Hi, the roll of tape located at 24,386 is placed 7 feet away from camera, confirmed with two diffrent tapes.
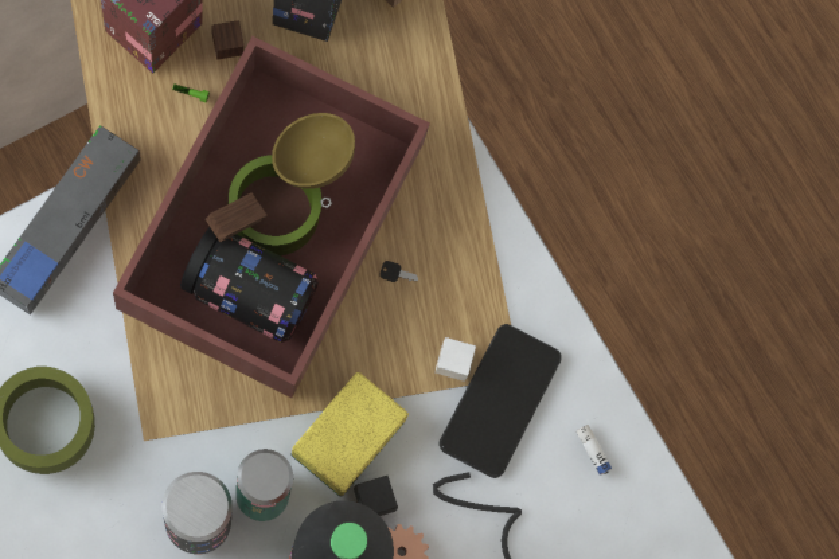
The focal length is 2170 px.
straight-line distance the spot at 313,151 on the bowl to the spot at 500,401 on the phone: 1 foot
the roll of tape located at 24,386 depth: 7 feet
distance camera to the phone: 7 feet
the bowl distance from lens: 7 feet
